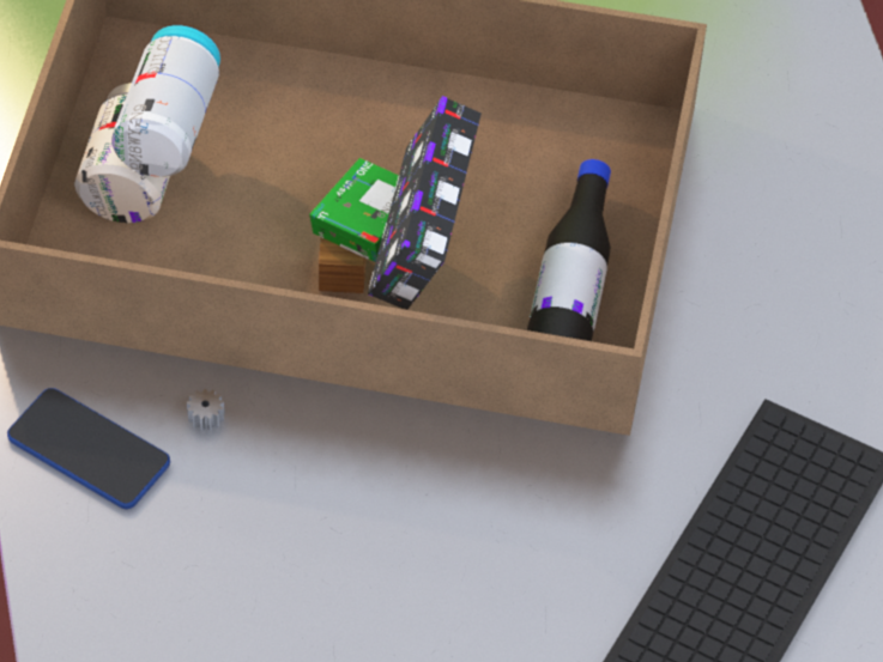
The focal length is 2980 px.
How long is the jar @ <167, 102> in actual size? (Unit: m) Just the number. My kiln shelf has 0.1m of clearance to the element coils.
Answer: 0.15
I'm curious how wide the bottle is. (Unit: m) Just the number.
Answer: 0.06
